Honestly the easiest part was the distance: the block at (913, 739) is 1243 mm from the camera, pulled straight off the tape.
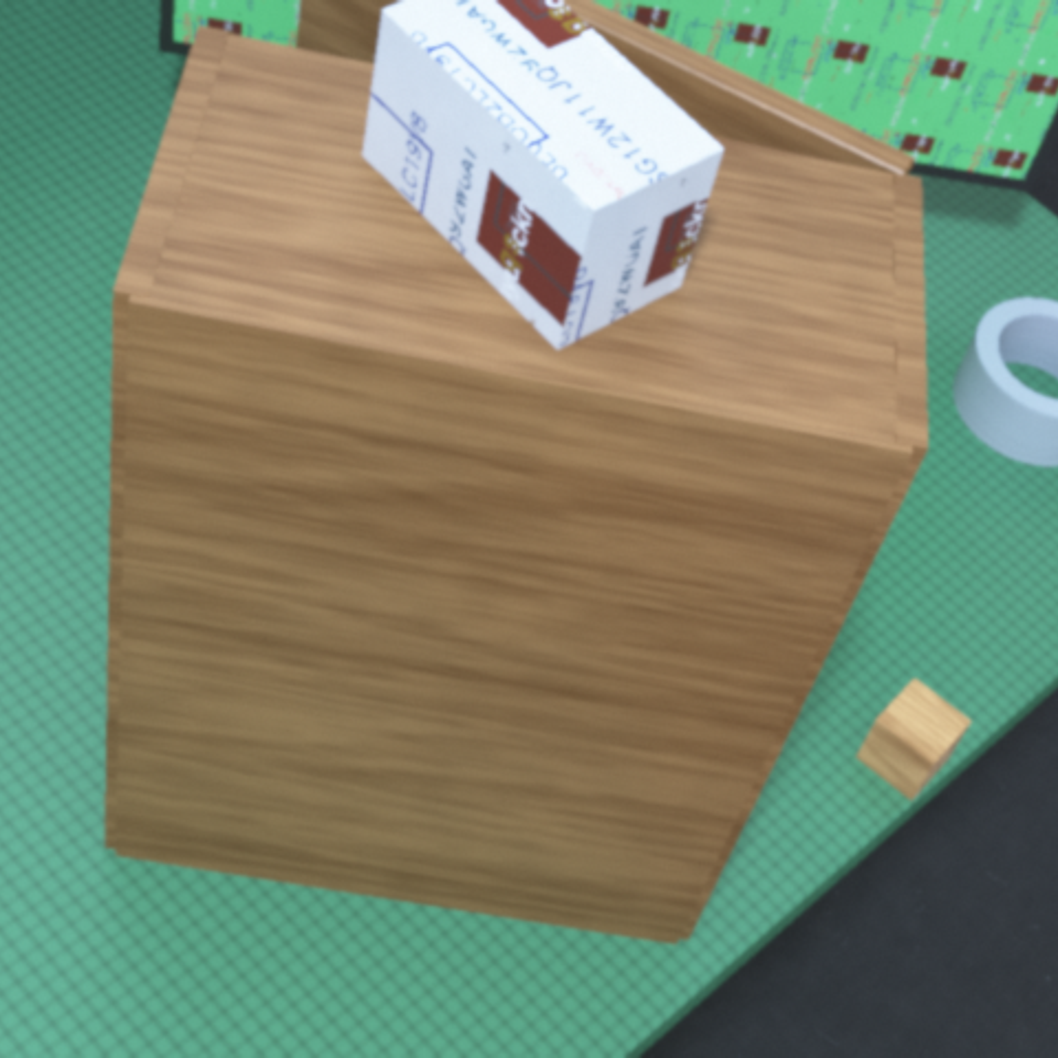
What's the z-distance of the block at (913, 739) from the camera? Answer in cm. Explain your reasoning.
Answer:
Depth ≈ 124.3 cm (your figure)
No estimate is needed, so the answer is 124.3 cm.
